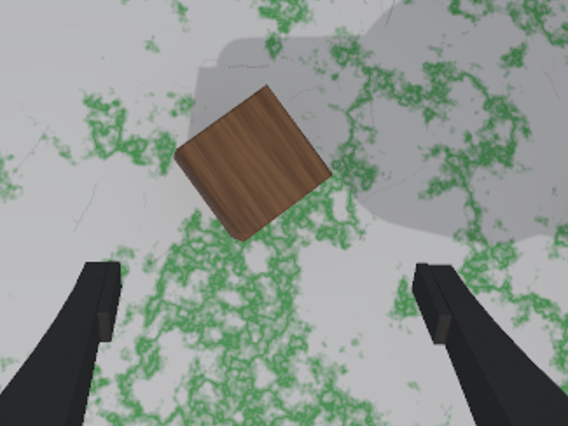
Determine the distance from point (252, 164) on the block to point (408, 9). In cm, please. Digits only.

8.7

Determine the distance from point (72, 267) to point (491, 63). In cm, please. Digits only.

15.7

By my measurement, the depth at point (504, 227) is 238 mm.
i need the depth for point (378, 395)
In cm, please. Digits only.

22.9

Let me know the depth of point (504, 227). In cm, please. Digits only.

23.8

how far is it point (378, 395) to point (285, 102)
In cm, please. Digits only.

10.6

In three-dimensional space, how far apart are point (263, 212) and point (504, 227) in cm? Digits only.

9.9

